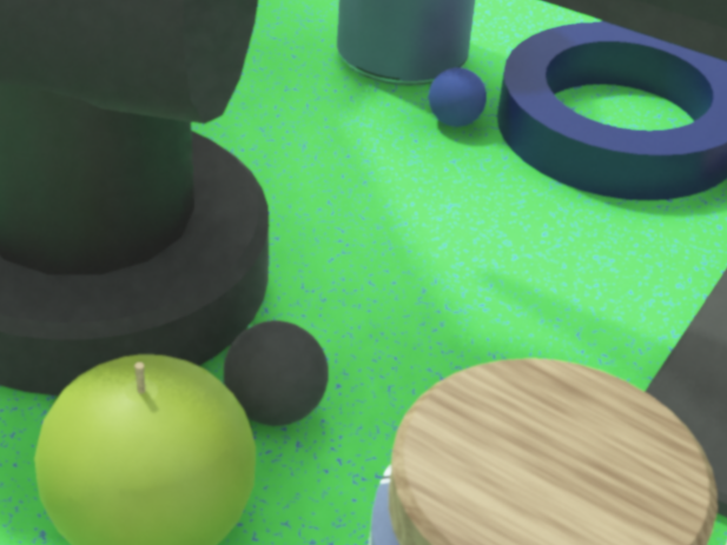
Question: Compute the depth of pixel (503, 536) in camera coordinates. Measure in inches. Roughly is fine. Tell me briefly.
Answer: The range from the camera to pixel (503, 536) is 9 inches.

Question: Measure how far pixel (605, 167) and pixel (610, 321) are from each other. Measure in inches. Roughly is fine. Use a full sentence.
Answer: Taking depth into account, pixel (605, 167) and pixel (610, 321) are 3 inches apart.

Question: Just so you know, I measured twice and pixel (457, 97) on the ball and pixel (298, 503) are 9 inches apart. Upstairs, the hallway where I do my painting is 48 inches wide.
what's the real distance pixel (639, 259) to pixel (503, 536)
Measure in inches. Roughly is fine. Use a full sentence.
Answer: The vector from pixel (639, 259) to pixel (503, 536) has a length of 12 inches.

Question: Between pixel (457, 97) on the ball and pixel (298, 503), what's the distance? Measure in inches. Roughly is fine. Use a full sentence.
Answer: The Euclidean distance from pixel (457, 97) on the ball to pixel (298, 503) measures 9 inches.

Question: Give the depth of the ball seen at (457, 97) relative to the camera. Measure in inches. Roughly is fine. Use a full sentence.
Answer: The camera sees the ball seen at (457, 97) at a depth of 23 inches.

